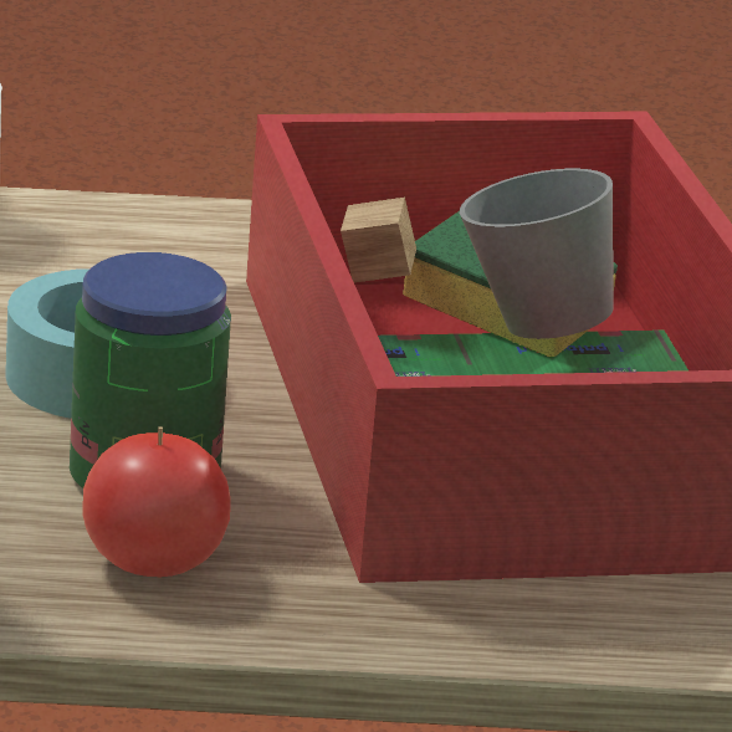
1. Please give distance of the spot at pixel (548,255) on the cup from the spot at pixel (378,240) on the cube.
Approximately 13 centimetres
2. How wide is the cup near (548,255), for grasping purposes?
Approximately 8 centimetres
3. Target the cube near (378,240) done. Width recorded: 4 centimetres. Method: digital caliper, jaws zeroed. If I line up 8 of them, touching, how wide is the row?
32 centimetres
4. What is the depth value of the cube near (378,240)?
Approximately 169 centimetres
